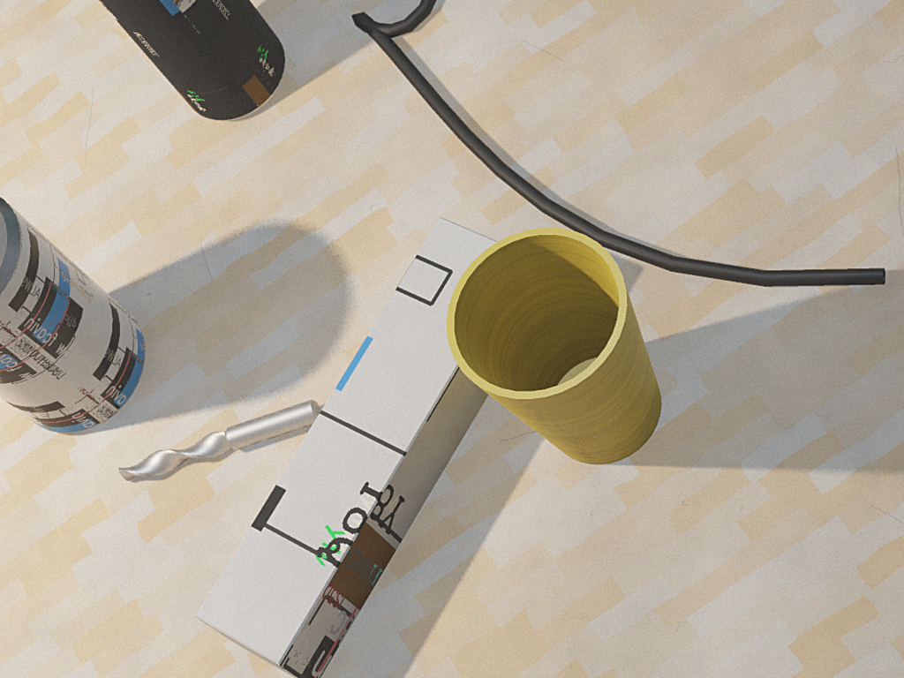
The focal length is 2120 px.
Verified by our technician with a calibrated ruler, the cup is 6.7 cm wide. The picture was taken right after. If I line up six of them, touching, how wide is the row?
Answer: 40.2 cm.
